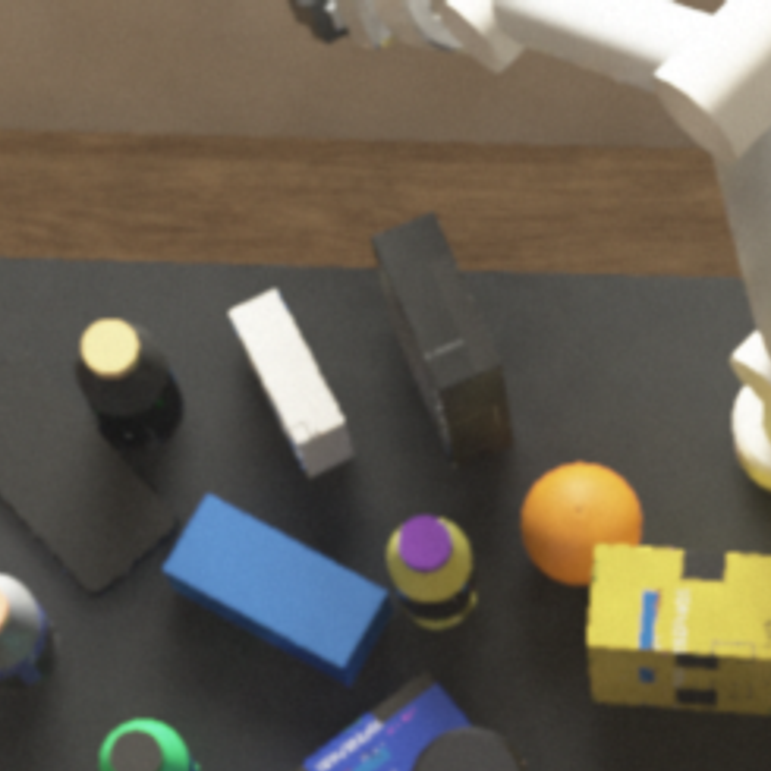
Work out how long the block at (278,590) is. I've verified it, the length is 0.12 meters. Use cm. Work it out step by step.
Actual size = 12.0 cm (as stated)
Answer: 12.0 cm
